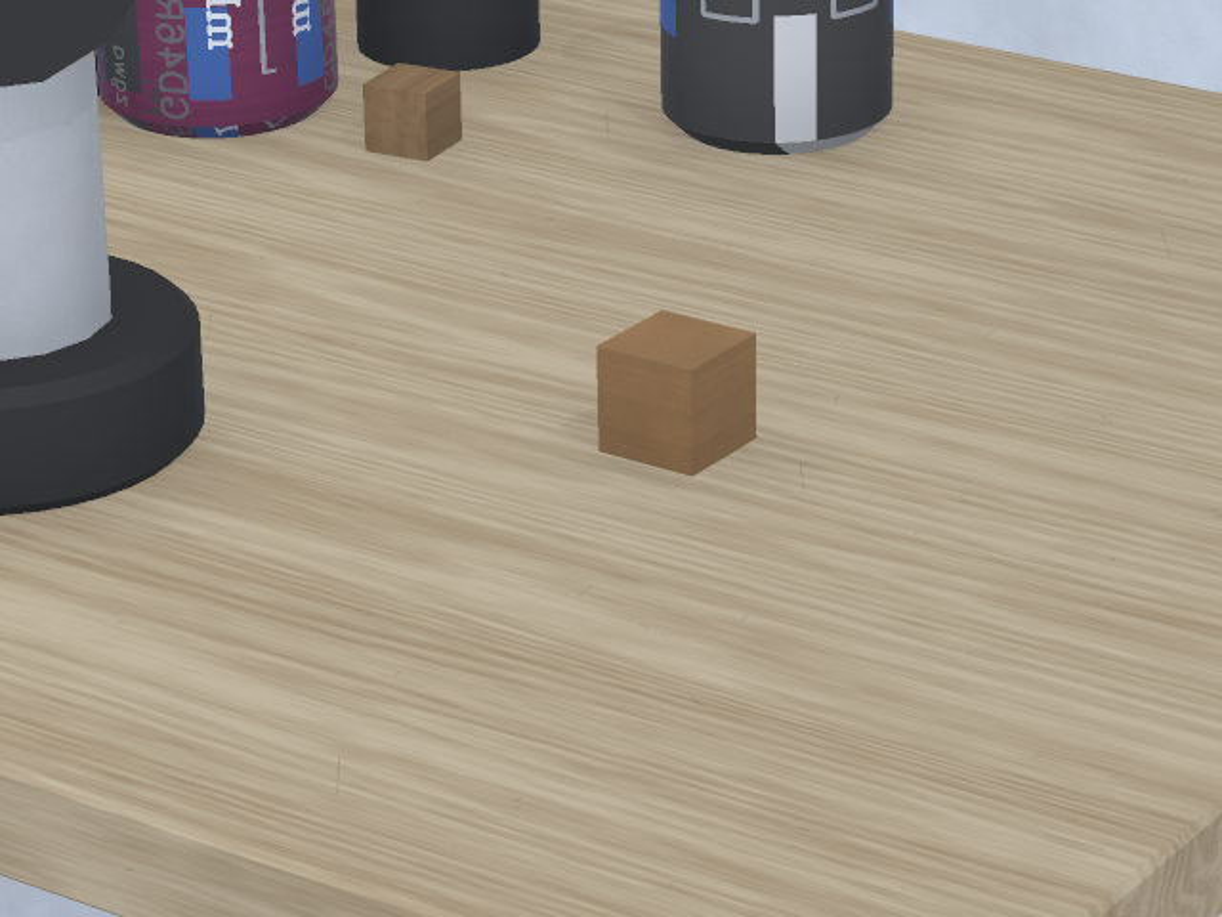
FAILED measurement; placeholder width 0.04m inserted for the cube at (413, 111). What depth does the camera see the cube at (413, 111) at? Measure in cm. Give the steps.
Physical size ≈ 3.0 cm
Edge pixels: (365, 112), (461, 112)
Apparent size = 461 - 365 = 96 px
Focal length ≈ 4690 px
Distance = focal length · physical size / apparent size = 4690 · 3.0 / 96 = 146.6 cm
